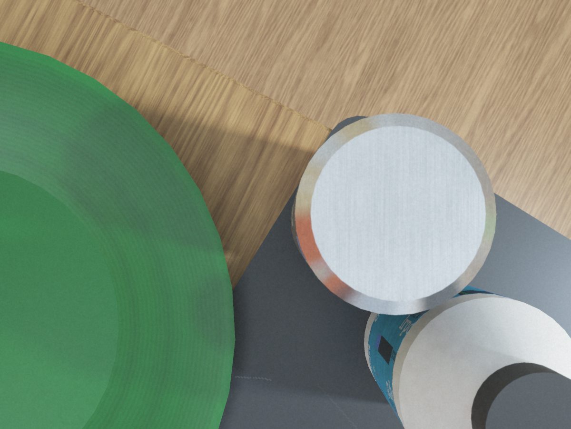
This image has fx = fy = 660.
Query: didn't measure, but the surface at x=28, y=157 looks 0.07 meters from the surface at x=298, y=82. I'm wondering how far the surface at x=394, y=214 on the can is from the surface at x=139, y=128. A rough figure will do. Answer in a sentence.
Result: My estimate is 0.15 meters.
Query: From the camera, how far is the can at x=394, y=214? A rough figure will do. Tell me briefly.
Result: Close to 0.17 meters.
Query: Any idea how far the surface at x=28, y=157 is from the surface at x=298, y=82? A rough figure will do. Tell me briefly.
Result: Close to 0.65 meters.
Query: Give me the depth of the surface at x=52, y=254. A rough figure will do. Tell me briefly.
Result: Estimated at 0.3 meters.
